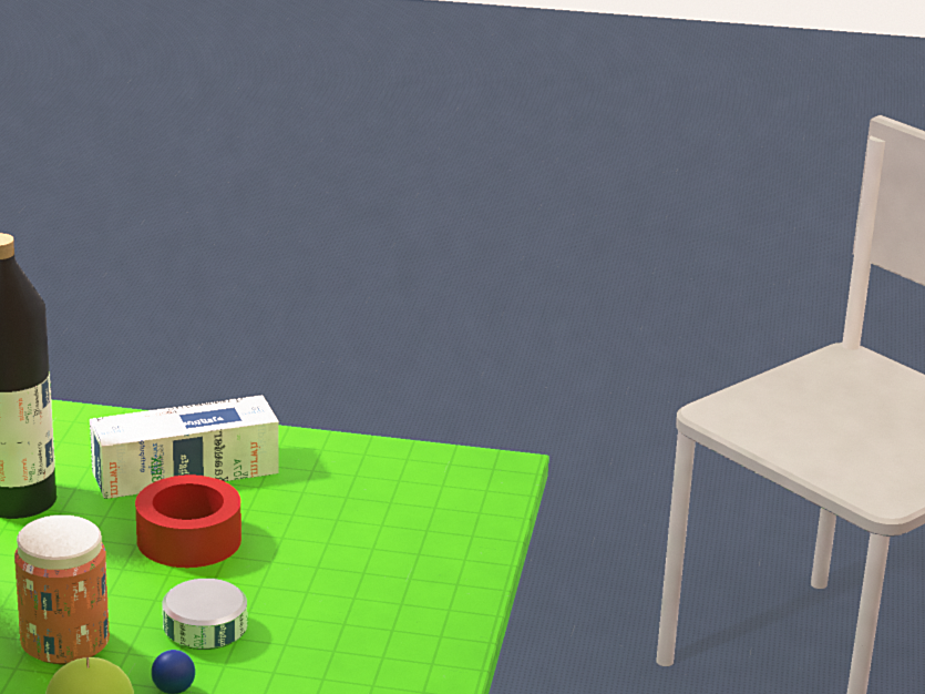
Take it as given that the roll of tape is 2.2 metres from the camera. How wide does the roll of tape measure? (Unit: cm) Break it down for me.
Depth ≈ 220.0 cm (from the question)
Edges: (136, 521), (240, 521)
Apparent size = 240 - 136 = 104 px
Focal length ≈ 2310 px
Actual size = depth × apparent size / focal length = 220.0 × 104 / 2310 = 9.9 cm
